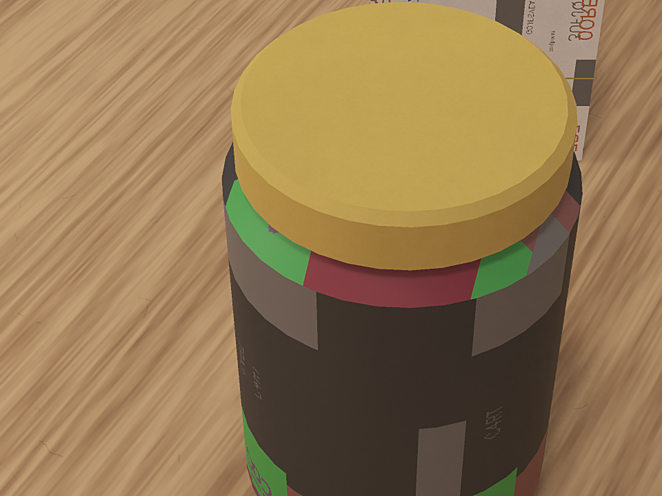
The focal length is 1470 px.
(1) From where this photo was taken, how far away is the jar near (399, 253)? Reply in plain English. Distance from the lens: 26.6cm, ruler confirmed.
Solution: The jar near (399, 253) is at a depth of 26.6cm.
